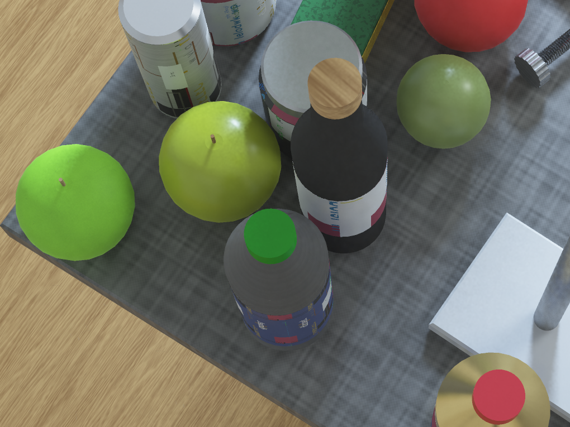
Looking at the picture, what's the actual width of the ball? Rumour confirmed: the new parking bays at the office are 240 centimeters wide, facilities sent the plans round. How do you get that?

Depth ≈ 94.8 cm
Edges: (396, 96), (489, 106)
Apparent size = √((489 − 396)² + (106 − 96)²) = 94 px
Focal length ≈ 1360 px
Real size = depth × apparent size ÷ focal length = 94.8 × 94 ÷ 1360 = 6.6 cm
